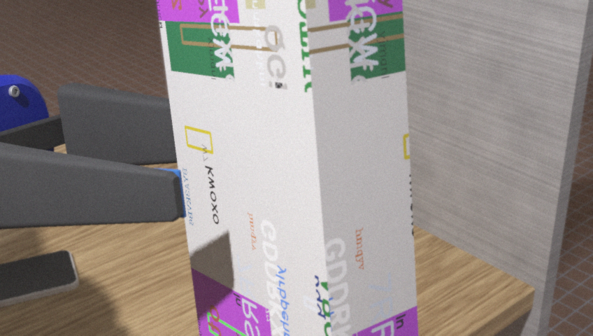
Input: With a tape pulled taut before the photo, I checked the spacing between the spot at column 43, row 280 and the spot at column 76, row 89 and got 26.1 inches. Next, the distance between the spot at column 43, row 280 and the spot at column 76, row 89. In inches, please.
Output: Straight line: 26.1 inches.
